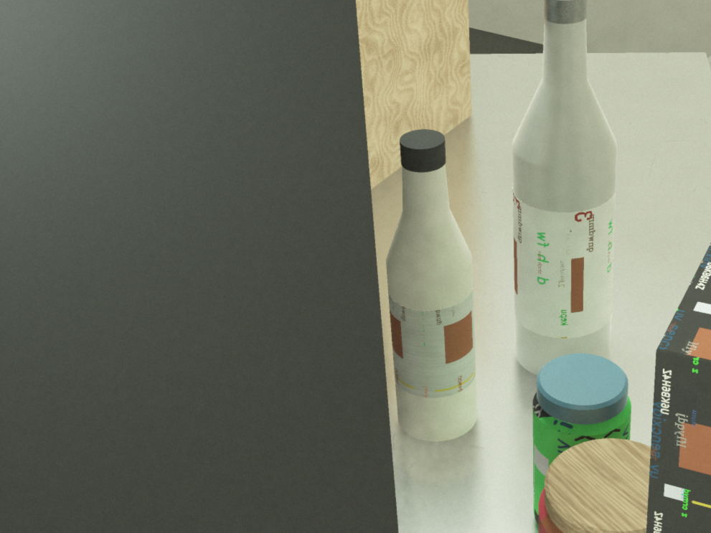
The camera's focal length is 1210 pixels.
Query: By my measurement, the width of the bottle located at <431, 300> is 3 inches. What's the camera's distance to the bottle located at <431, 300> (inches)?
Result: about 42.7 inches
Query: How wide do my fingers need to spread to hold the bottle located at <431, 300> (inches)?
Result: 3 inches
